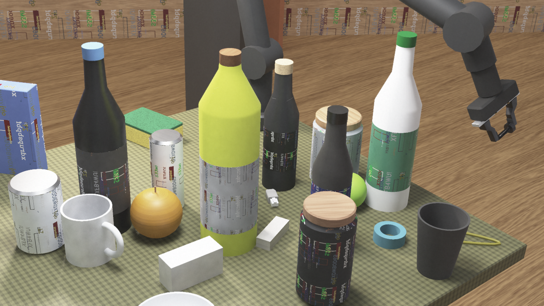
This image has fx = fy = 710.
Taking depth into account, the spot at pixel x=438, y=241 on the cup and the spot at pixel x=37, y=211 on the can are 0.575 metres apart.
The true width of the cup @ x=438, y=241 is 0.064 metres.
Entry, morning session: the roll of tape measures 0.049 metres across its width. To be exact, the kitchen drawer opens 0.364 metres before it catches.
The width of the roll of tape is 0.049 metres.
